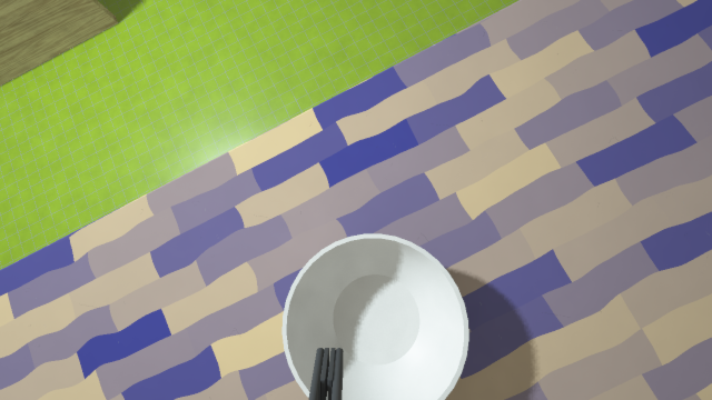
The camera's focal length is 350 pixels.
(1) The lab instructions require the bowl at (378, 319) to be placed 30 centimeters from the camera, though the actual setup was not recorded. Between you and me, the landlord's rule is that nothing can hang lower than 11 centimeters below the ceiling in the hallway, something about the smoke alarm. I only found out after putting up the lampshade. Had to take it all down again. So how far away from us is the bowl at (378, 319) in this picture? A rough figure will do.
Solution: It's about 26 centimeters away.
